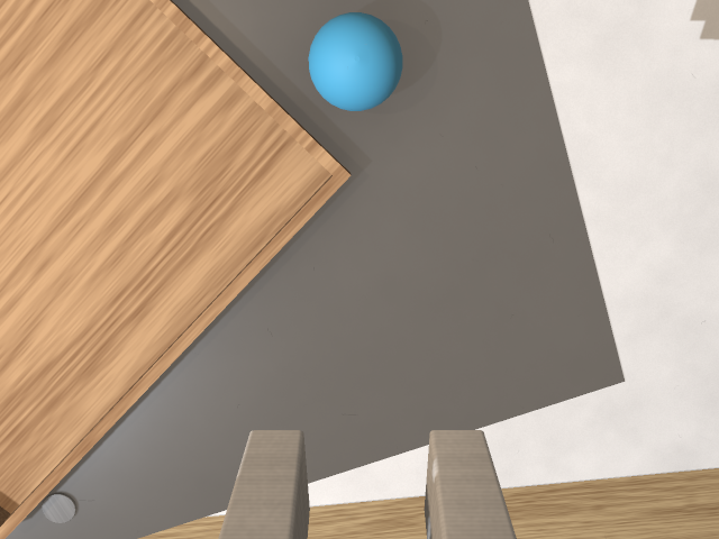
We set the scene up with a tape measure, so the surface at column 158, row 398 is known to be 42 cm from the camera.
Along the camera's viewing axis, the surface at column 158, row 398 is 42 cm out.
